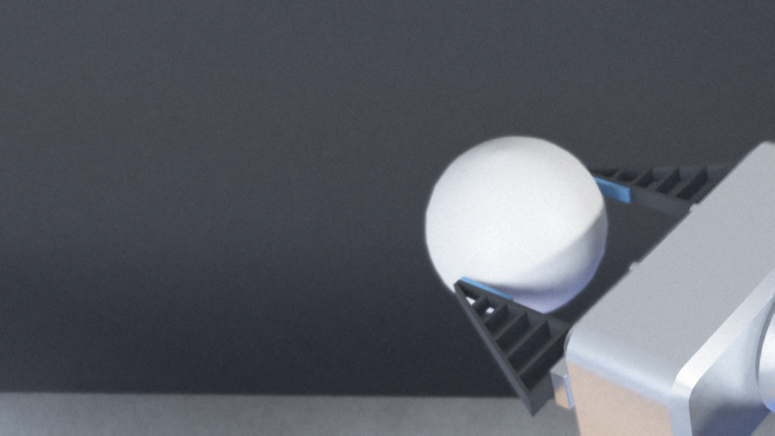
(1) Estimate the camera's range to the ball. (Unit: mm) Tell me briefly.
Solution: I'd say 414 millimeters.
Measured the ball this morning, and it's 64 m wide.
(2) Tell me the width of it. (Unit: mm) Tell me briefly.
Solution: I think there's been a mix-up: it looks like 64 millimeters, not 64 m.
